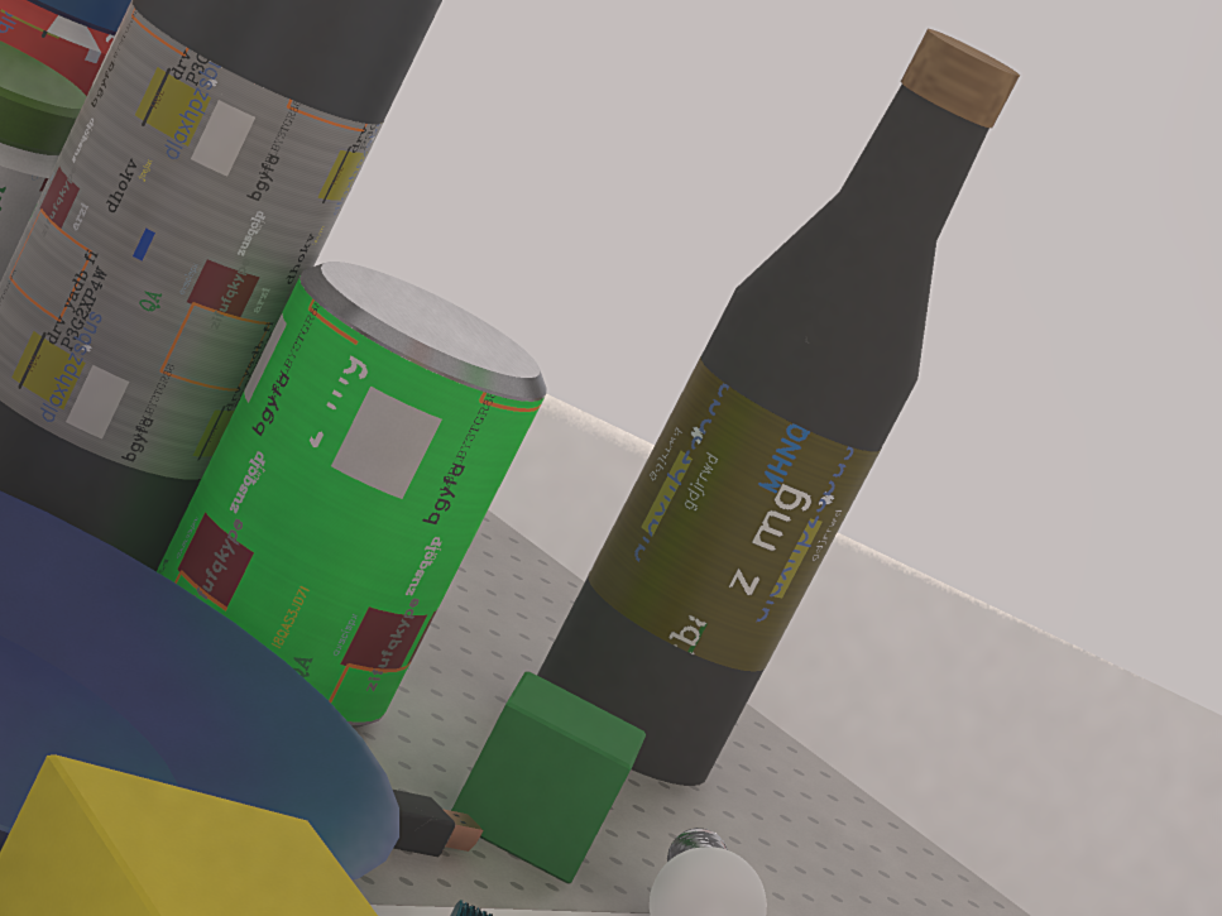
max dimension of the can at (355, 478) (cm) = 10.9
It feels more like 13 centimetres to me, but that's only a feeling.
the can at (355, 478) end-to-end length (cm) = 10.9
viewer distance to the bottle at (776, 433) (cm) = 112.1
